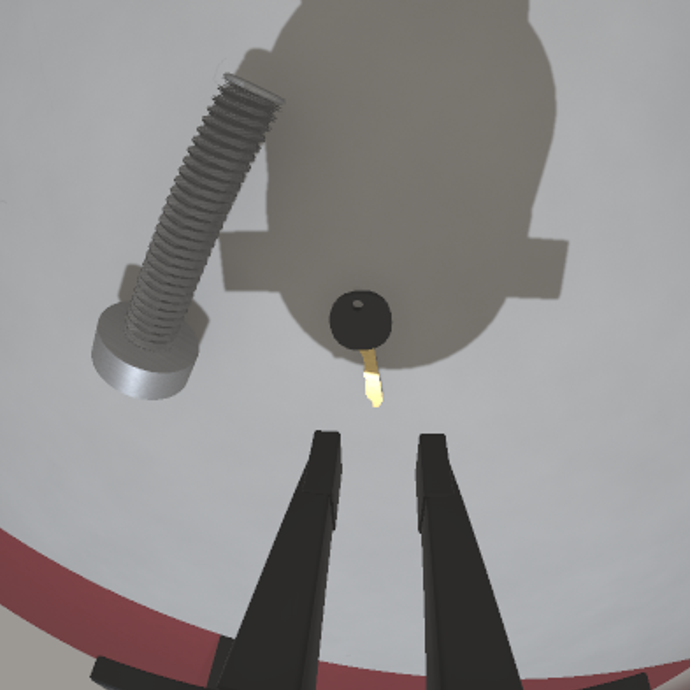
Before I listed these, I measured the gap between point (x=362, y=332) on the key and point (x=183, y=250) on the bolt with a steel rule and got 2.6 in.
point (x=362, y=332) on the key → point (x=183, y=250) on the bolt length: 2.6 in
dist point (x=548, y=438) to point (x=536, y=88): 5.4 in
